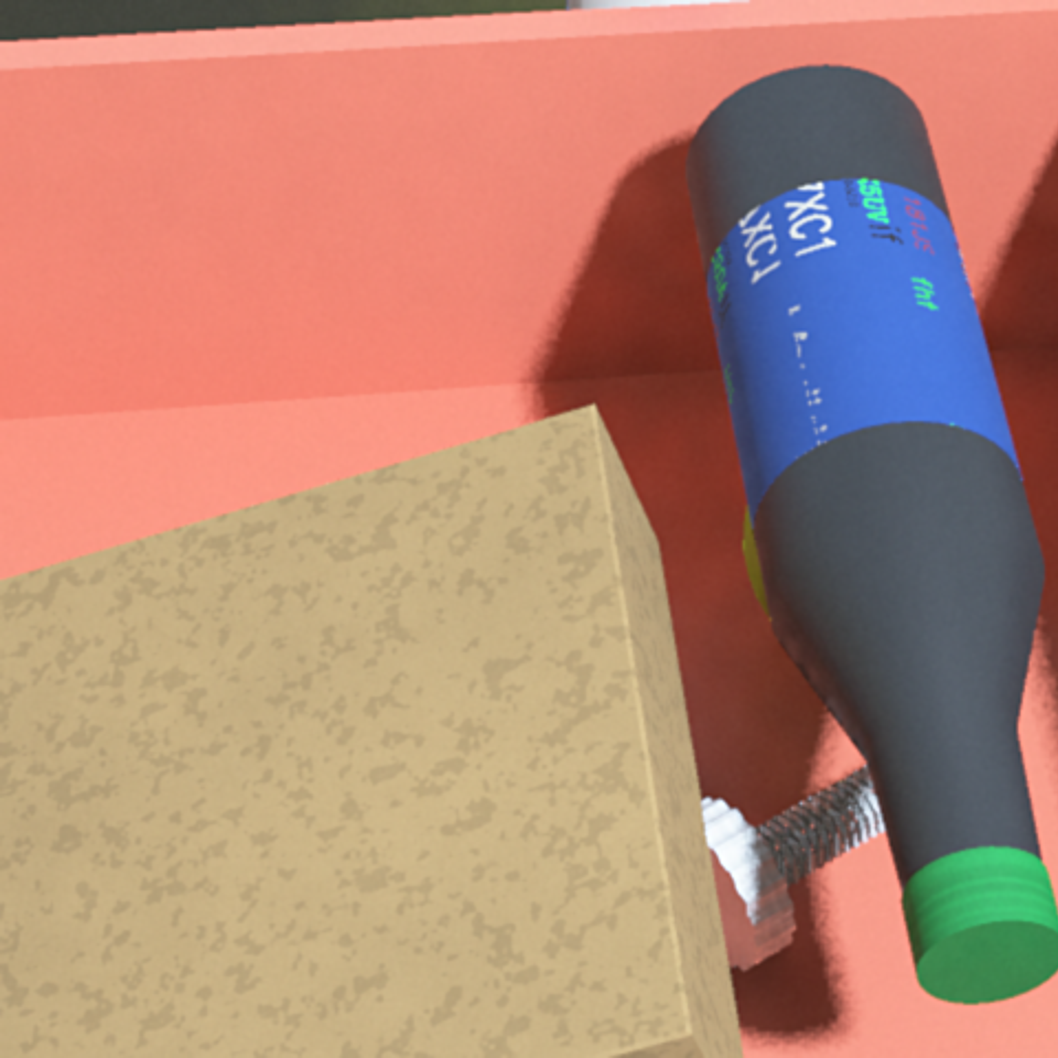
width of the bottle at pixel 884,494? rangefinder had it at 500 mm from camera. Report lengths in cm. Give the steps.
Distance = 50.0 cm (your figure)
Opposite edges: (761, 568), (1026, 501)
Span in the image = √((1026 − 761)² + (568 − 501)²) = 273 px
Focal length ≈ 3000 px
Actual span = distance × span in the image / focal length = 50.0 × 273 / 3000 = 4.5 cm
